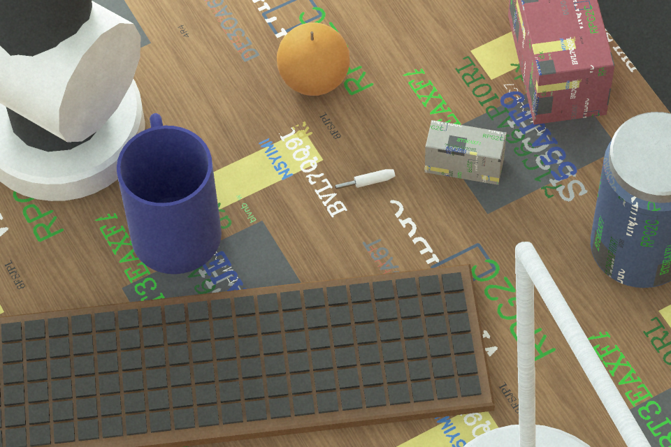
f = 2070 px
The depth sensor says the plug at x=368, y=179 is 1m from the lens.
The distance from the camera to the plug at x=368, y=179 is 1m.
